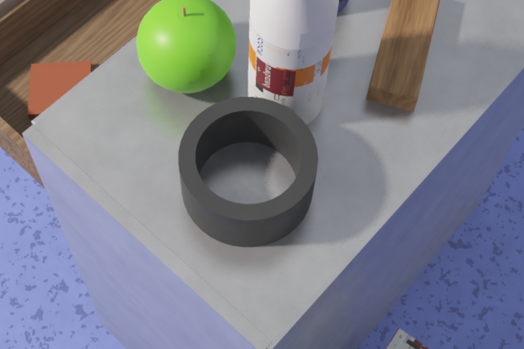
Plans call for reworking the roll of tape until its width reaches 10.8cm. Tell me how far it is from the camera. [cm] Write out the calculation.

Physical size ≈ 9.7 cm
Edge pixels: (179, 172), (316, 172)
Size in the image = 316 - 179 = 137 px
Focal length ≈ 860 px
Distance = focal length * physical size / size in the image = 860 * 9.7 / 137 = 60.9 cm
